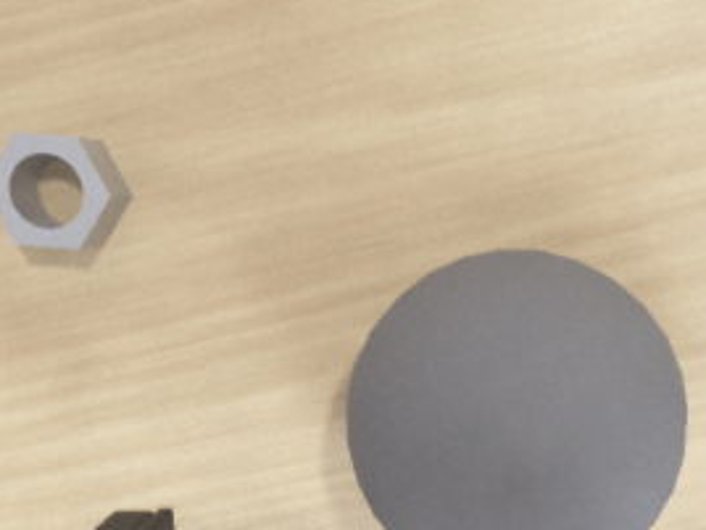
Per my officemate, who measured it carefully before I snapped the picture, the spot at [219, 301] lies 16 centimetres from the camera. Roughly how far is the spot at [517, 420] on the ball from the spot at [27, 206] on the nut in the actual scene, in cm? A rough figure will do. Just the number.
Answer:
9
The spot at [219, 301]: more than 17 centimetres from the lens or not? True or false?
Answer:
false
